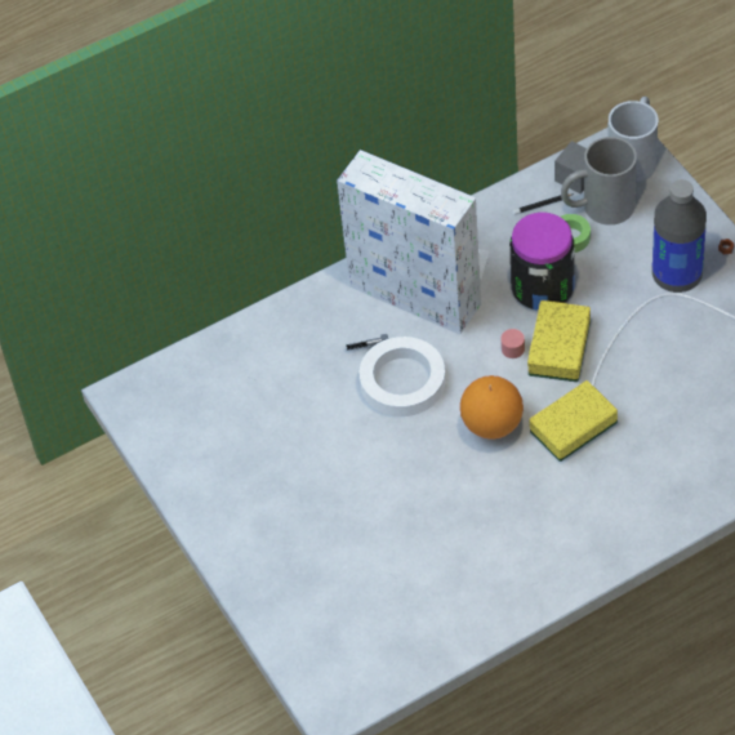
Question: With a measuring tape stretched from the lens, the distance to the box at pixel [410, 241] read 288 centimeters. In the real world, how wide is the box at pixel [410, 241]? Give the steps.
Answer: Distance ≈ 288.0 cm (as stated)
Endpoints: (341, 212), (478, 271)
Span in the image = √((478 − 341)² + (271 − 212)²) = 149 px
Focal length ≈ 2450 px
True span = distance × span in the image ÷ focal length = 288.0 × 149 ÷ 2450 = 17.5 cm
